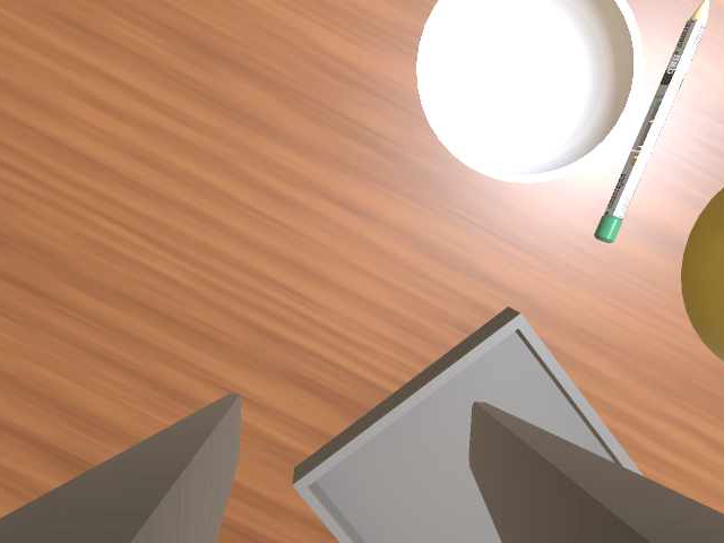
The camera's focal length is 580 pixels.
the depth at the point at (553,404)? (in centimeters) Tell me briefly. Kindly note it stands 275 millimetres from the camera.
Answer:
27.5 cm from the camera.
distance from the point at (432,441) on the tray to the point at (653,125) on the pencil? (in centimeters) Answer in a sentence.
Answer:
It comes to 17.2 cm.
